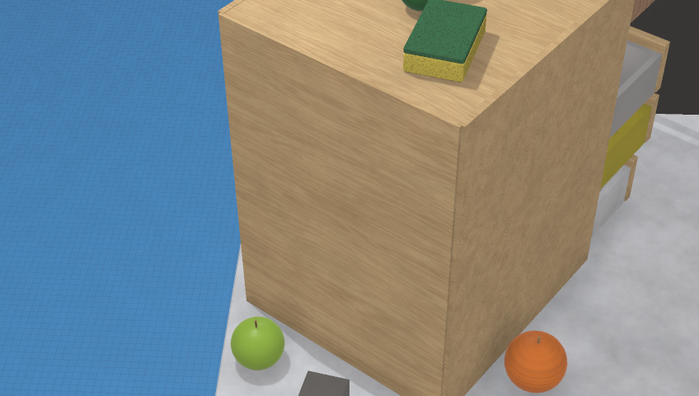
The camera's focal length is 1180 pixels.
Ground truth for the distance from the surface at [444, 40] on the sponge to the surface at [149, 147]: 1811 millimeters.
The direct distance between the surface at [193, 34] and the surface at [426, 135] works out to 2182 millimeters.
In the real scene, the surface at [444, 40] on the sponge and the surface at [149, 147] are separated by 1811 millimeters, point to point.
